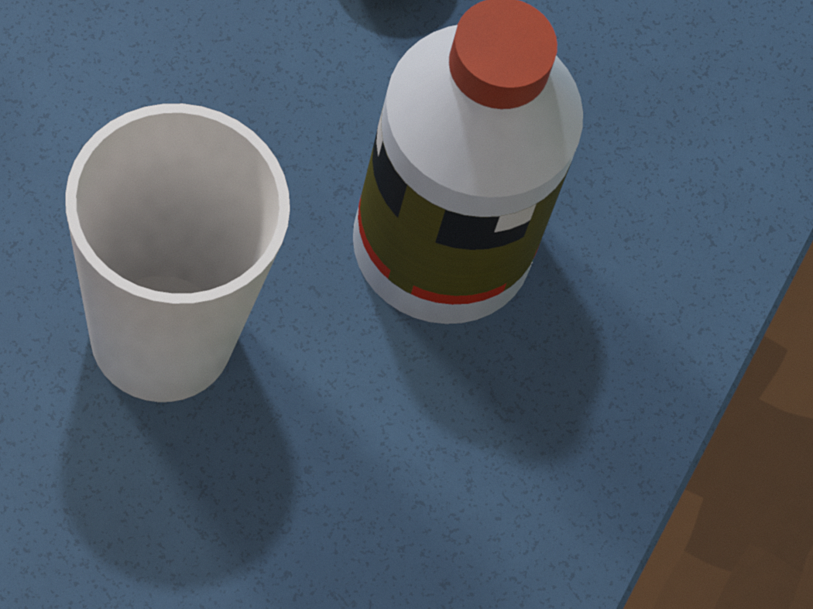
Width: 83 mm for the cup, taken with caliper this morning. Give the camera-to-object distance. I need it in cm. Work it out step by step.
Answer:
Actual size = 8.3 cm (given)
Endpoints: (76, 269), (286, 230)
Size in the image = sqrt((286 - 76)^2 + (269 - 230)^2) = 214 px
Focal length: about 2820 px
Depth = focal length * actual size / size in the image = 2820 * 8.3 / 214 = 109.4 cm
